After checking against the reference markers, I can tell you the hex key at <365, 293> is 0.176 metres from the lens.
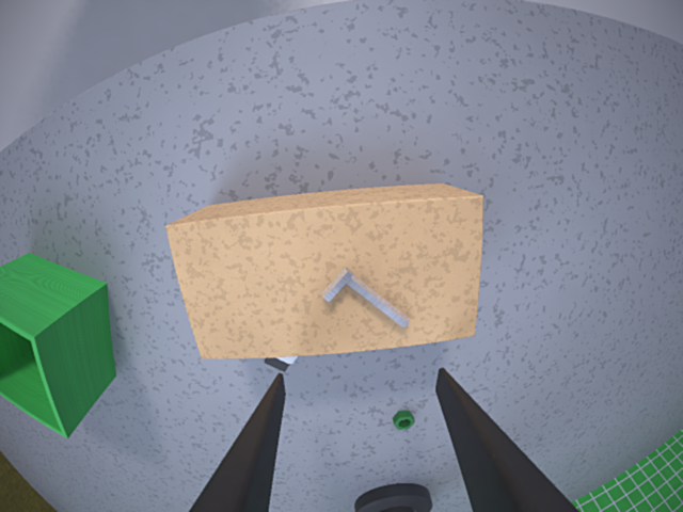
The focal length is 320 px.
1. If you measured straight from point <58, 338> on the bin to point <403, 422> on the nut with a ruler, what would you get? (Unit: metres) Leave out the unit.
0.339
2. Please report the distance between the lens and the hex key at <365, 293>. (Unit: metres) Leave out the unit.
0.176
